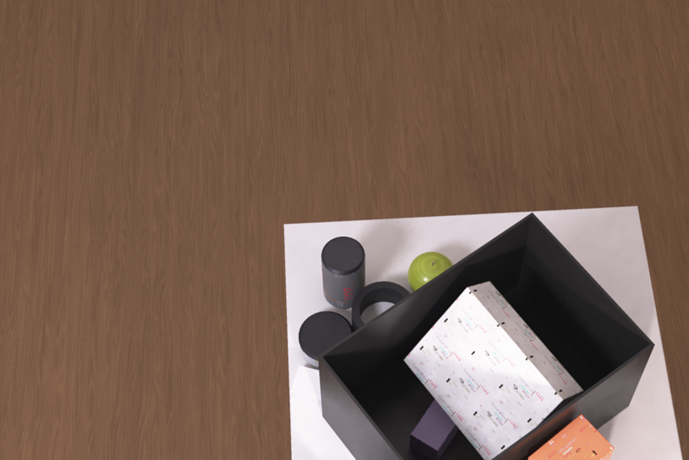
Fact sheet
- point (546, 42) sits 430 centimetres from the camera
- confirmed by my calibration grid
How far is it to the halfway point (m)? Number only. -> 2.15
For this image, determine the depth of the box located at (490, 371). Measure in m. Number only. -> 2.54
